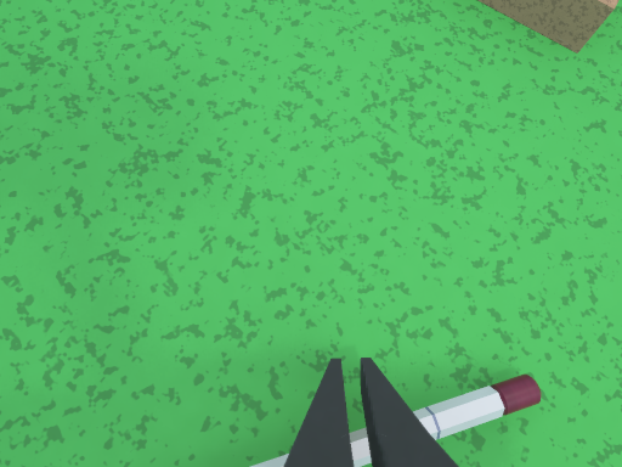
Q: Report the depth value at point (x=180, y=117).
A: Estimated at 18 cm.
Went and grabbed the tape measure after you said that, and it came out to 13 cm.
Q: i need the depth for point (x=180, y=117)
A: 13 cm.
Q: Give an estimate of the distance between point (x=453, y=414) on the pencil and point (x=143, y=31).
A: 12.8 cm
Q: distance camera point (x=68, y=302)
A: Depth: 11 cm.
